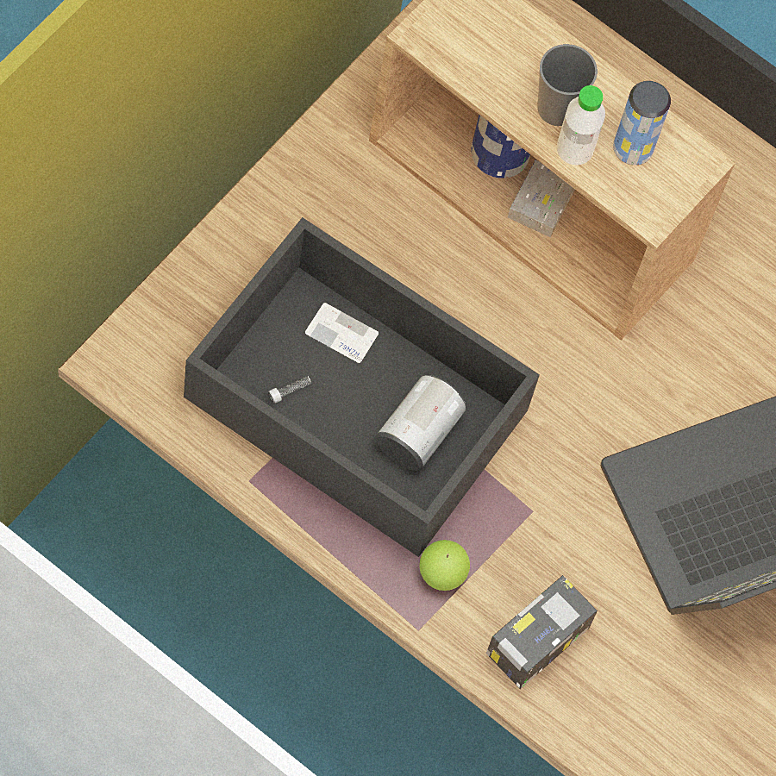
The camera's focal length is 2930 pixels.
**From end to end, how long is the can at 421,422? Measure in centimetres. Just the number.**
13

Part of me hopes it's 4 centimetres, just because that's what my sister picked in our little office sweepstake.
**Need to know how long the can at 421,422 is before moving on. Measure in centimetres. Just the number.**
13

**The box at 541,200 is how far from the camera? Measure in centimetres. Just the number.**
401

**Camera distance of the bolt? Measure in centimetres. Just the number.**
389

